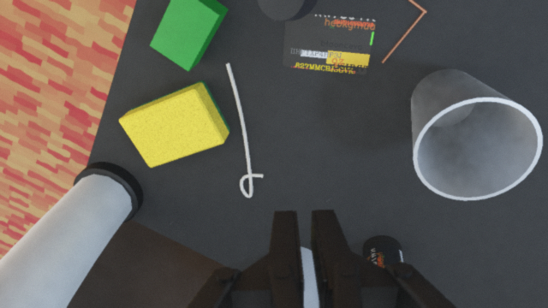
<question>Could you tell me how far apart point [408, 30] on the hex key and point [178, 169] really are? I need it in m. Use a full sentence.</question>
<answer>The straight-line distance between point [408, 30] on the hex key and point [178, 169] is 0.311 m.</answer>
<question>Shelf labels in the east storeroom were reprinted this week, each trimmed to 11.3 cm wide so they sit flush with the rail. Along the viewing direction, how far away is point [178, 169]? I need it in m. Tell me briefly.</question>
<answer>Point [178, 169] sits 0.489 m from the camera.</answer>
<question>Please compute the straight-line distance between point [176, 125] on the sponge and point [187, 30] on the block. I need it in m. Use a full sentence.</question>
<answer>The segment joining point [176, 125] on the sponge and point [187, 30] on the block has a length of 0.105 m.</answer>
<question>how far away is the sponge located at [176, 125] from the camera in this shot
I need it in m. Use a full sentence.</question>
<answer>Seen from the camera, the sponge located at [176, 125] lies at a depth of 0.419 m.</answer>
